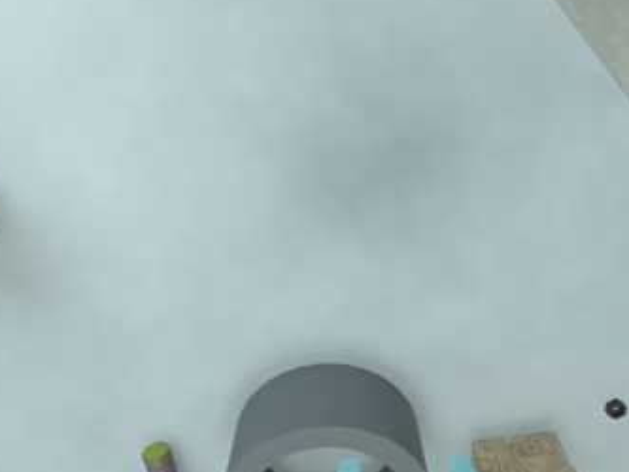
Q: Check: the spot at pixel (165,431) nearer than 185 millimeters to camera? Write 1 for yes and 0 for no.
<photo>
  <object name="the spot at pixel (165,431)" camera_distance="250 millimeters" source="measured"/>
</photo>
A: 0
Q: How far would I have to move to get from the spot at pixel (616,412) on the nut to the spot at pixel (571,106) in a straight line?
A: It comes to 142 millimeters.
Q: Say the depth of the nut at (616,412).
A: It's 240 millimeters away.
